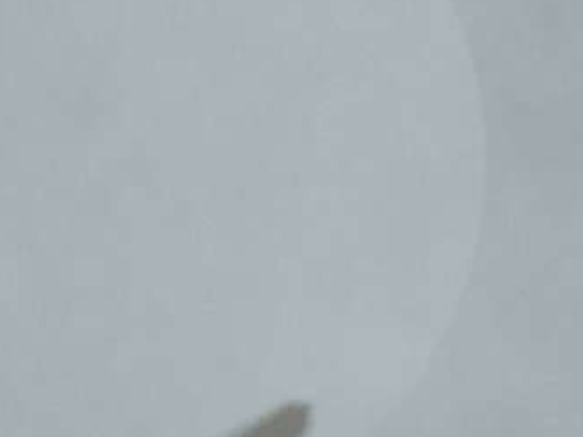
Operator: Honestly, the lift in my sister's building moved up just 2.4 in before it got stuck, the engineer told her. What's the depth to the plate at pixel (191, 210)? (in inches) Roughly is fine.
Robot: 5 in.
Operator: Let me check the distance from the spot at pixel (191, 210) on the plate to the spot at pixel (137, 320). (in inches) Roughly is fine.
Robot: 1 in.
